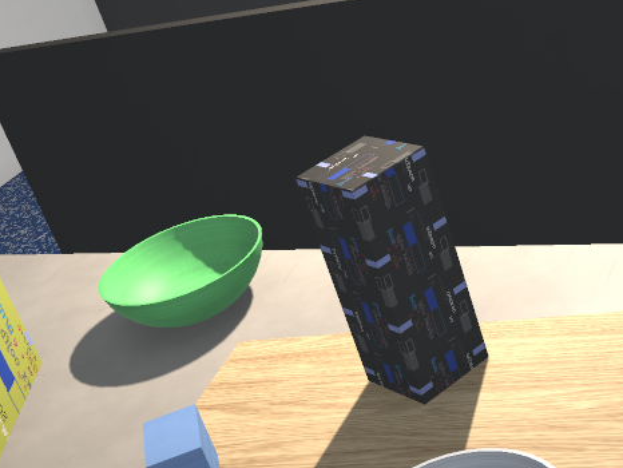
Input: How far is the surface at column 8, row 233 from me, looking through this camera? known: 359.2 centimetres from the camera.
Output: 359.2 centimetres.
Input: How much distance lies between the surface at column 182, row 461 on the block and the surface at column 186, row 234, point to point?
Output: Roughly 42.2 centimetres.
